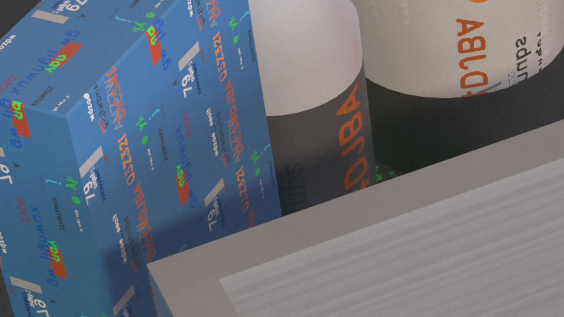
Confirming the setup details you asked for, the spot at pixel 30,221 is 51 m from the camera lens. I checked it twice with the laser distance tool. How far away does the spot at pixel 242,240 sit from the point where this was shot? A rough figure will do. About 44 cm.
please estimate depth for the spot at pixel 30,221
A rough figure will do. About 51 cm, going by the photo. Is 51 m a typo?
